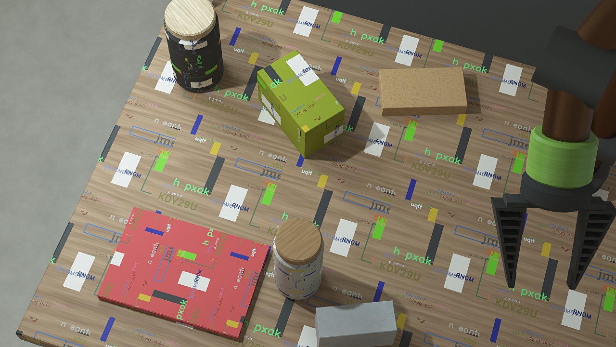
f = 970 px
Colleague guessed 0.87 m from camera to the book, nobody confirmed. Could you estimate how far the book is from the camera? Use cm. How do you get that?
Real size ≈ 20.1 cm
Edges: (115, 251), (254, 292)
Size in the image = √((254 - 115)² + (292 - 251)²) = 145 px
Distance = focal length × real size / size in the image = 970 × 20.1 / 145 = 134.5 cm
